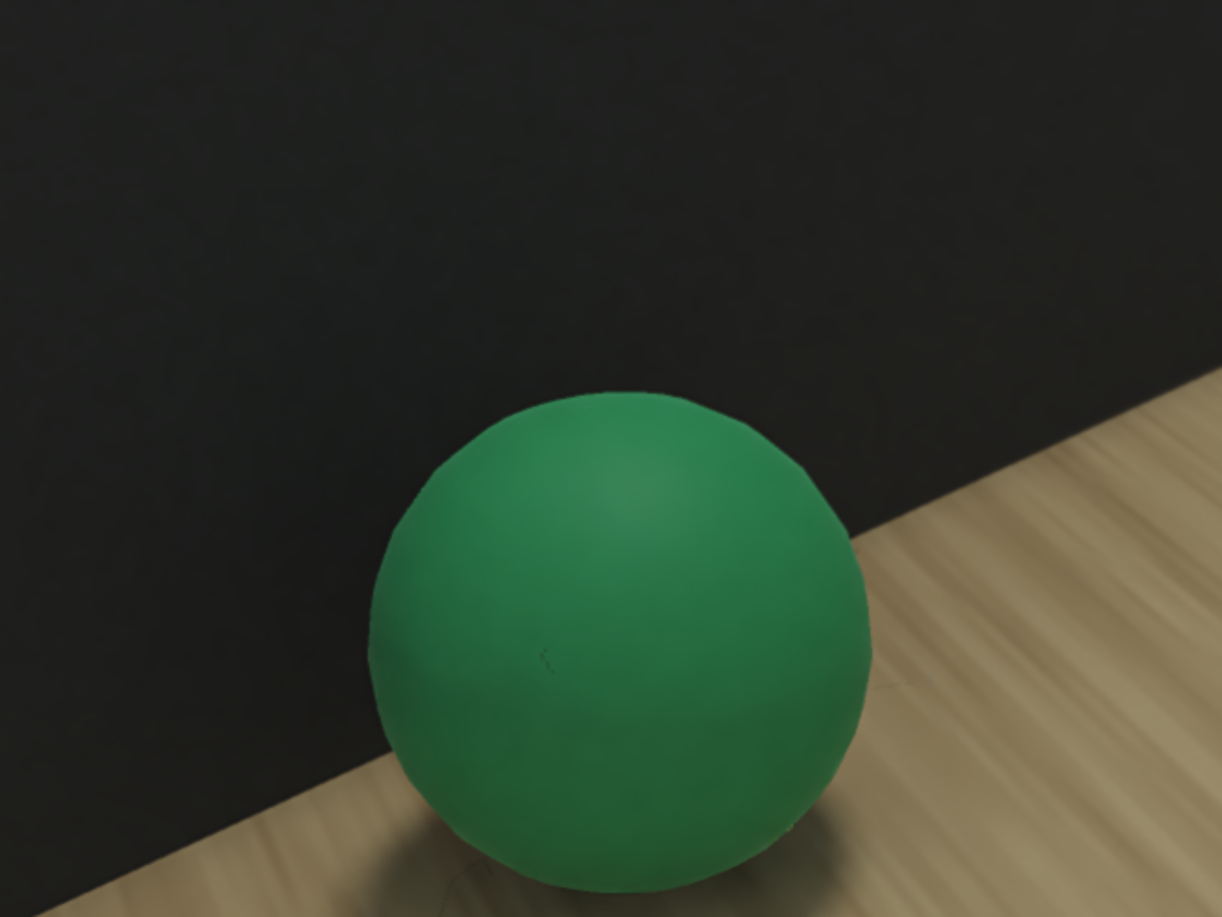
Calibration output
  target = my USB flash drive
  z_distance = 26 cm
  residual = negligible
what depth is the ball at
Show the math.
Real size ≈ 3.8 cm
Edge pixels: (376, 692), (866, 594)
Size in pixels = √((866 - 376)² + (692 - 594)²) = 500 px
Focal length ≈ 2710 px
Distance = focal length · real size / size in pixels = 2710 · 3.8 / 500 = 20.6 cm
